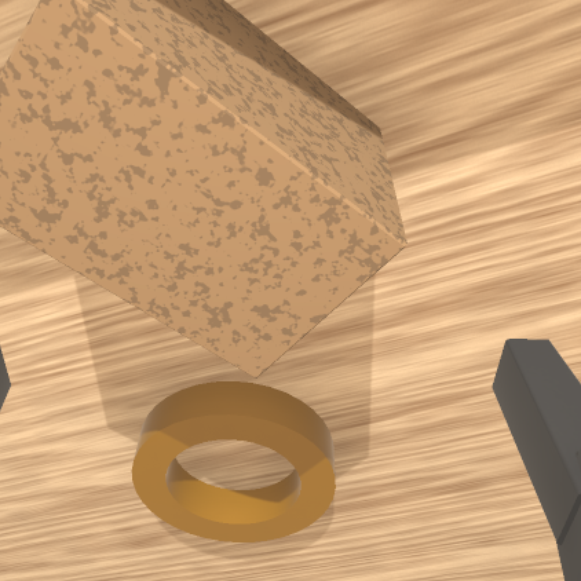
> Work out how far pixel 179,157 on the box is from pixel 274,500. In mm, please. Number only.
272
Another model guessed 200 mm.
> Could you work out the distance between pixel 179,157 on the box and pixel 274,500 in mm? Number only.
272
